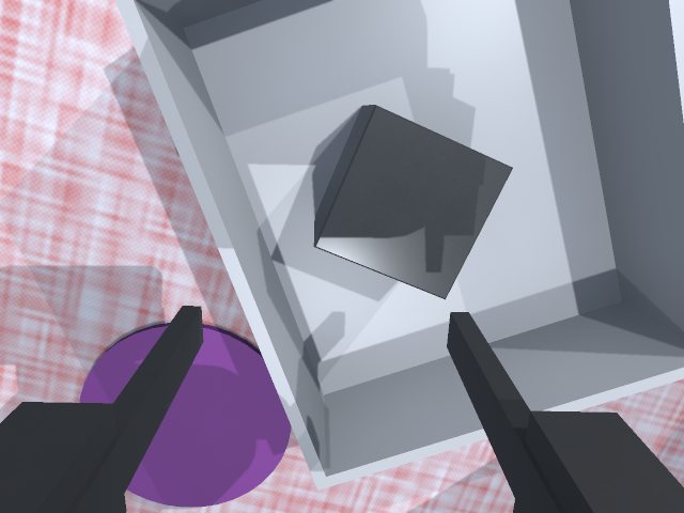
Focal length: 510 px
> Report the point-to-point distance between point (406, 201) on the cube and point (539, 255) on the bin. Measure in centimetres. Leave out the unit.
9.2
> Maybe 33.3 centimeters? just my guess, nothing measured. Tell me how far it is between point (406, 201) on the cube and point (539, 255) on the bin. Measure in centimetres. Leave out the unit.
9.2
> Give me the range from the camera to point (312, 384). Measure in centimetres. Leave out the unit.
22.1
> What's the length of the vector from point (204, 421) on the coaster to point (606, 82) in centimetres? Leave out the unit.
22.5
